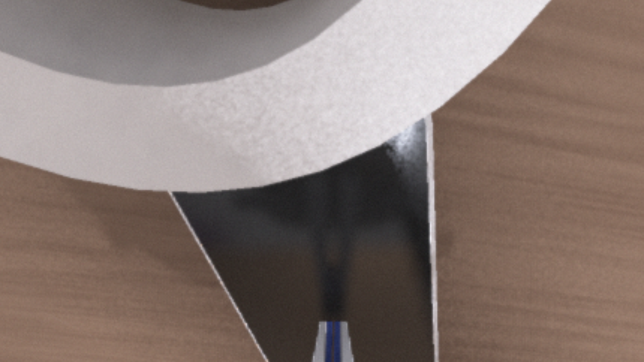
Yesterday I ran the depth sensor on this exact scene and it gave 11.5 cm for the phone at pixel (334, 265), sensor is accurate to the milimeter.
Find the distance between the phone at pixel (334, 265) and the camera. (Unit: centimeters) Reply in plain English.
11.5 centimeters, as you mentioned.
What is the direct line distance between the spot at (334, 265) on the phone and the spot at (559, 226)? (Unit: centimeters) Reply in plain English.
It comes to 7.2 centimeters.
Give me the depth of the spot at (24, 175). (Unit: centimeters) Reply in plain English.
Depth: 10.9 centimeters.
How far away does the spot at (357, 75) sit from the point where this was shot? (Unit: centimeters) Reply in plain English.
4.4 centimeters.
